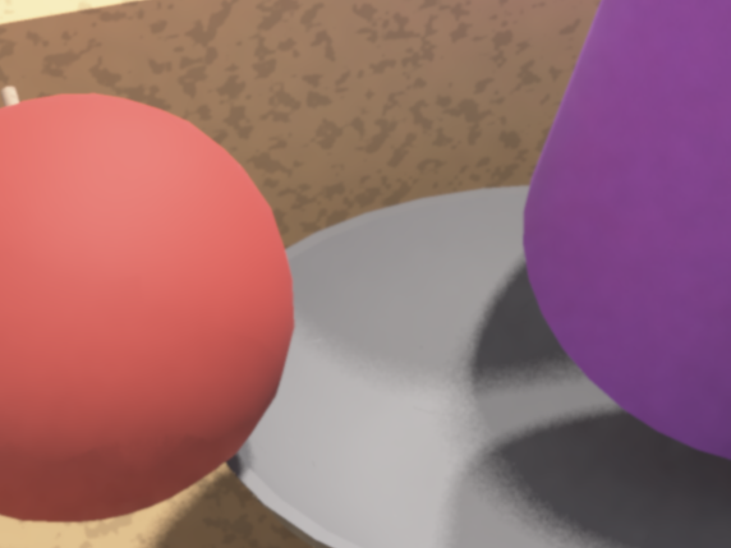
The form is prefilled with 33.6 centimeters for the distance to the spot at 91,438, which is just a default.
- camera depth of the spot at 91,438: 46.1 centimeters
